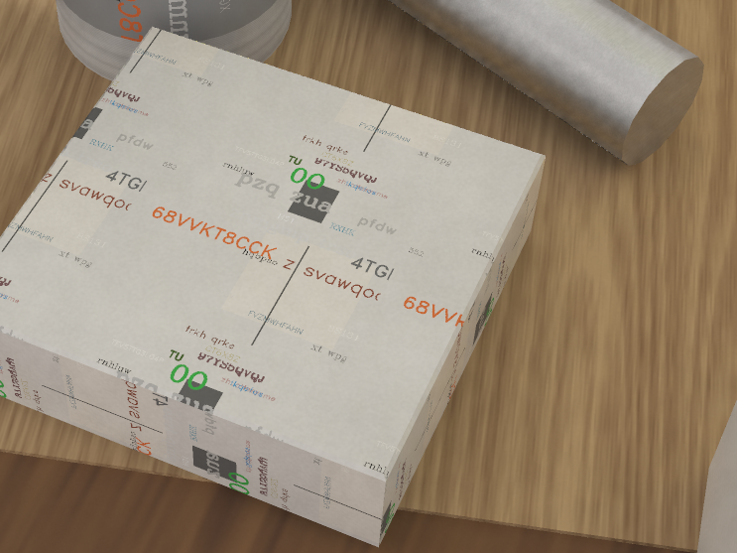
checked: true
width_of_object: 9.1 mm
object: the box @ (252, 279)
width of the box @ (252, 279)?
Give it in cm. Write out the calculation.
9.1 mm can't be right, so I'll go by the picture.
Depth ≈ 32.4 cm
Endpoints: (39, 182), (470, 355)
Size in pixels = √((470 − 39)² + (355 − 182)²) = 464 px
Focal length ≈ 1650 px
True size = depth × size in pixels / focal length = 32.4 × 464 / 1650 = 9.1 cm
